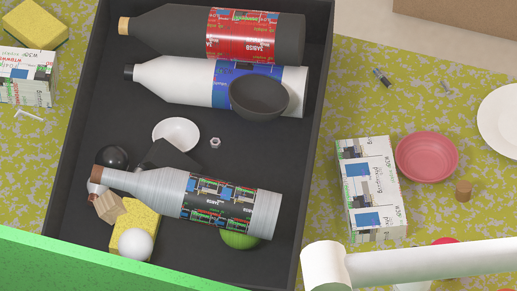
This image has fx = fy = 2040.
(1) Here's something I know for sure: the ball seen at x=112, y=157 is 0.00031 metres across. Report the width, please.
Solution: 0.00031 metres can't be right. It looks like about 0.05 metres.
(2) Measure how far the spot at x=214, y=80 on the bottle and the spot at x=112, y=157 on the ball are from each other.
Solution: 0.23 metres
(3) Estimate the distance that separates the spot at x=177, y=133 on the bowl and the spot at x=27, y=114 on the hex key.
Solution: 0.26 metres
